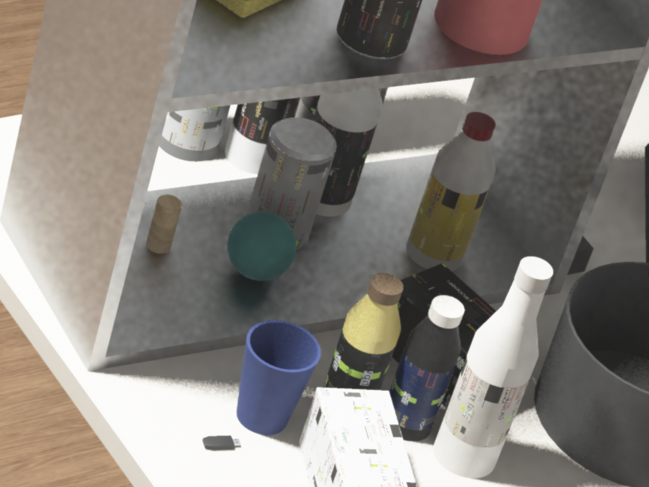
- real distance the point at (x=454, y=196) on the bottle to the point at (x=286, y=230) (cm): 17
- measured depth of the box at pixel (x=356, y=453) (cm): 222
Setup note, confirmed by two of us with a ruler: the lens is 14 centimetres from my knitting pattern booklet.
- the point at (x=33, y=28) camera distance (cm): 386
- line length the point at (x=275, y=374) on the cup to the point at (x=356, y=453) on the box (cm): 10
